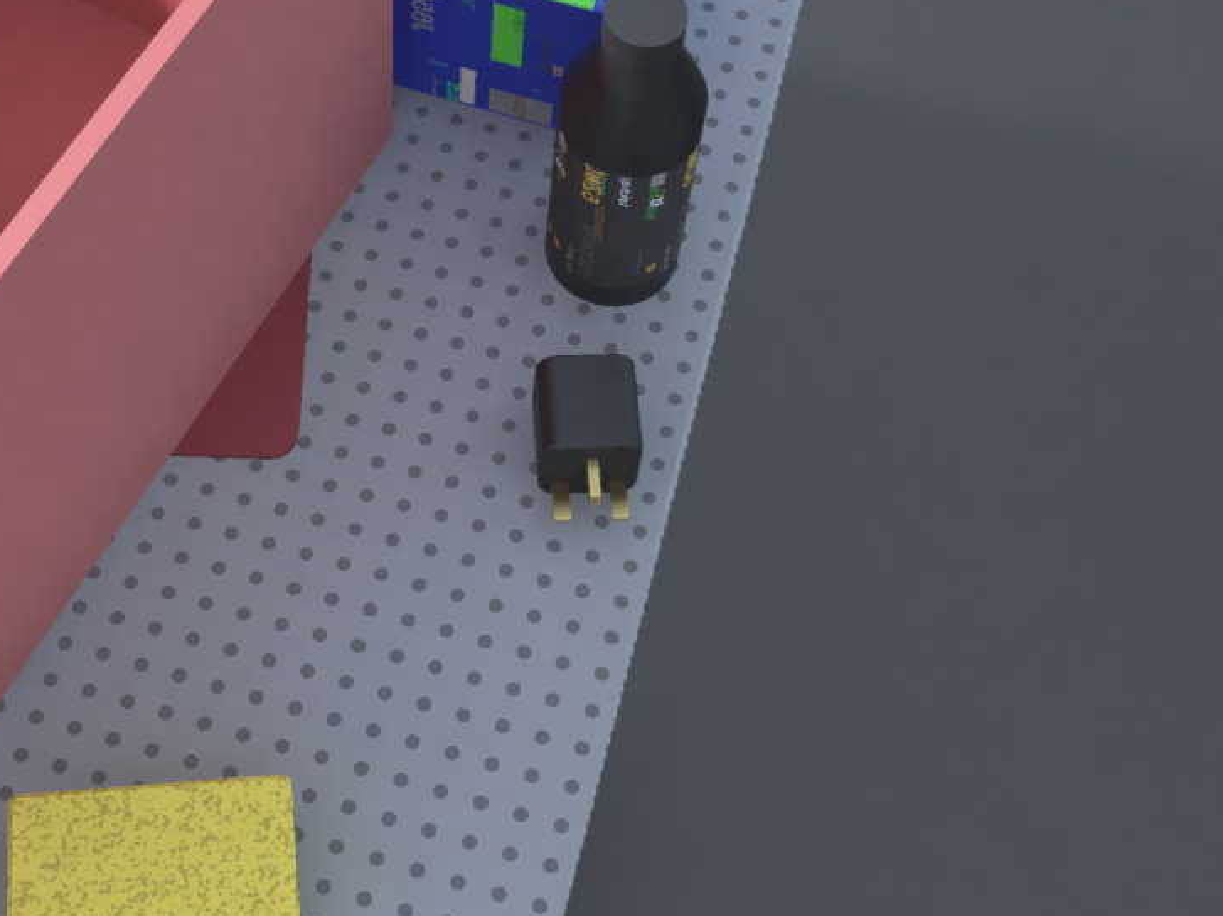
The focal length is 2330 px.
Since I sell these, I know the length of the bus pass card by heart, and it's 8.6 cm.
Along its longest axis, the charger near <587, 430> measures 5.7 cm.
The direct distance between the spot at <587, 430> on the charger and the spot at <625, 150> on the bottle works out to 10.6 cm.
